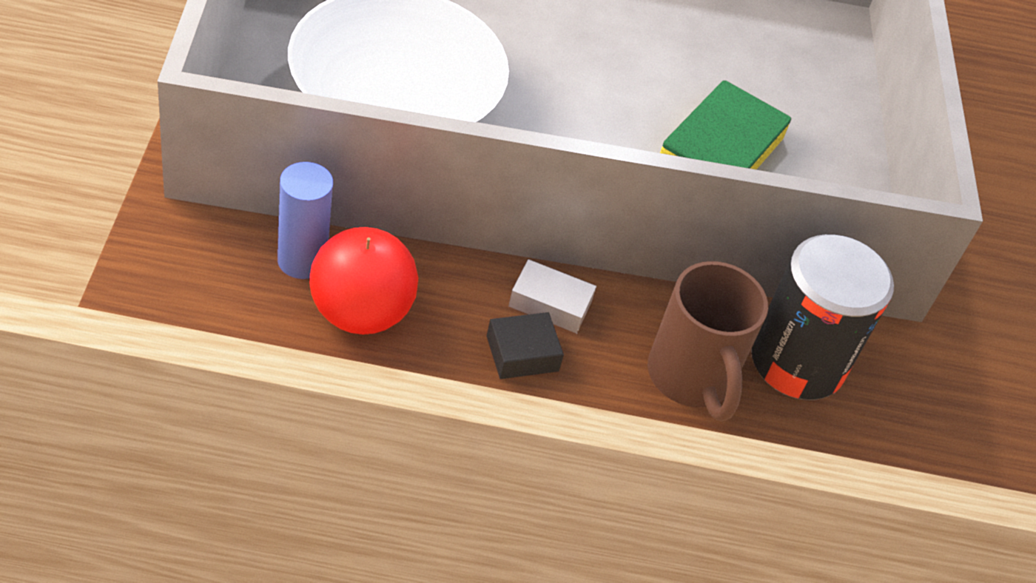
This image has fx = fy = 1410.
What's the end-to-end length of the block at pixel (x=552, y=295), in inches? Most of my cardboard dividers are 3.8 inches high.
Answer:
2.2
